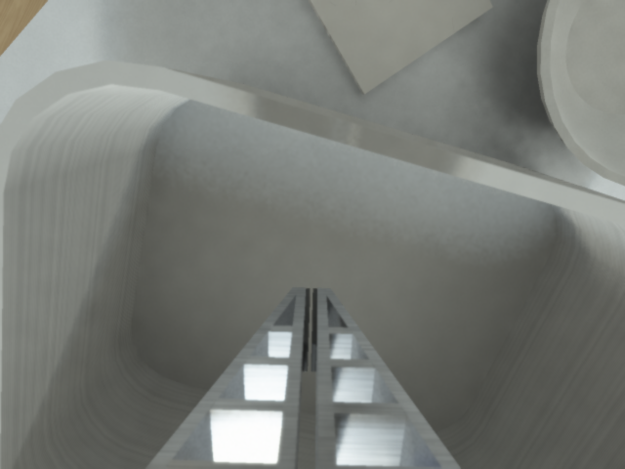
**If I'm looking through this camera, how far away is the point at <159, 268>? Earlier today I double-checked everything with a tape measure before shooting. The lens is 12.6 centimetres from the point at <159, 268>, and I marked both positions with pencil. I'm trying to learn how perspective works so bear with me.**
12.6 centimetres.

